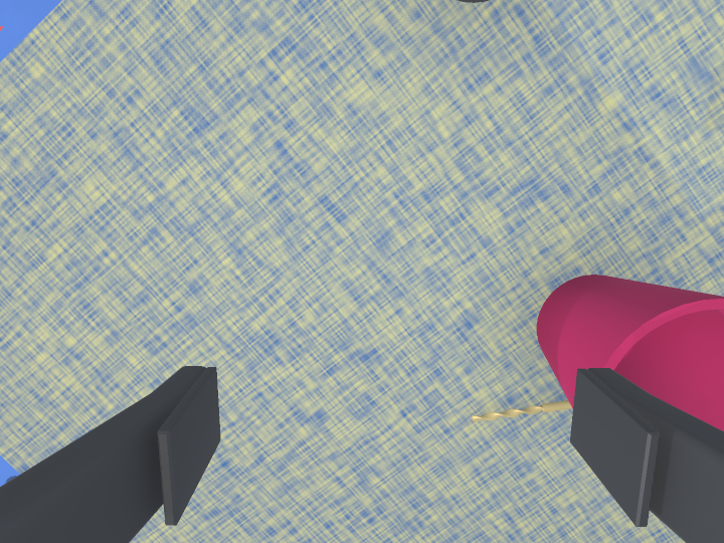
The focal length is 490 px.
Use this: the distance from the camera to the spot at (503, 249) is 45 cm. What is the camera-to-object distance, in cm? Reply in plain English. The camera is 45 cm from the spot at (503, 249).
